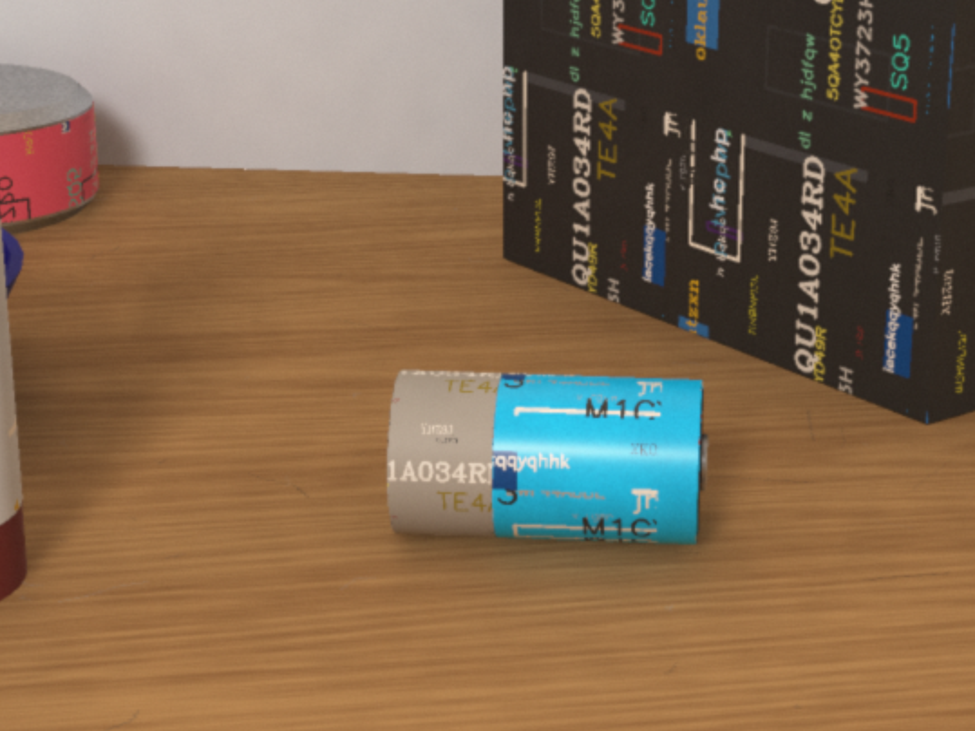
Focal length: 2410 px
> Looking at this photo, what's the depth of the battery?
The camera is 18.4 inches from the battery.
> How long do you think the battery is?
It's about 2.4 inches long.
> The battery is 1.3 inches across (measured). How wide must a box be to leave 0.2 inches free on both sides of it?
Going by the figure you gave, it's 1.7 inches.
